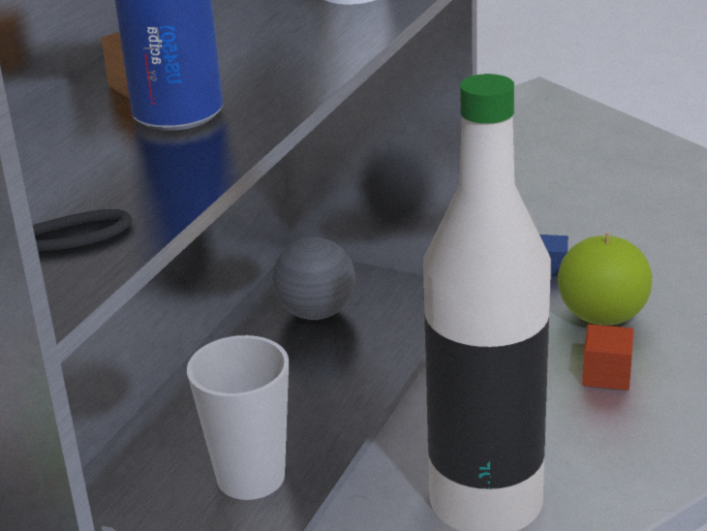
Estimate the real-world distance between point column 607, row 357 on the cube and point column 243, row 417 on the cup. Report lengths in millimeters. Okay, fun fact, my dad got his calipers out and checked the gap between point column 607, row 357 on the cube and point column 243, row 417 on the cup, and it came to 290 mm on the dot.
290
